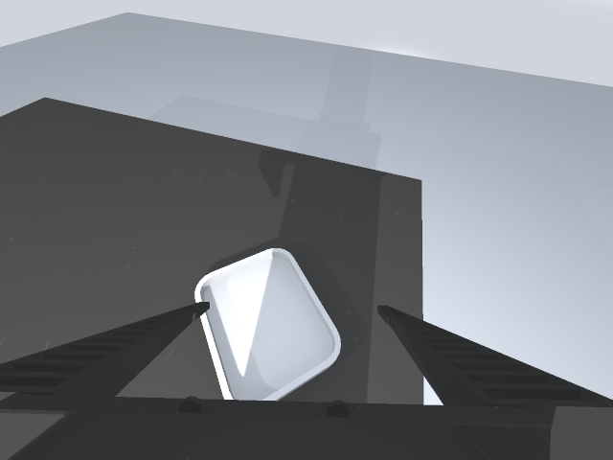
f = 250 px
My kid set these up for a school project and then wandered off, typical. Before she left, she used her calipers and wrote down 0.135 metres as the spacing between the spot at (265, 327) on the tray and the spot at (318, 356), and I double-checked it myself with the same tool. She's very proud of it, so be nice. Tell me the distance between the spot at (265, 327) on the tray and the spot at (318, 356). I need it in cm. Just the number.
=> 13.5
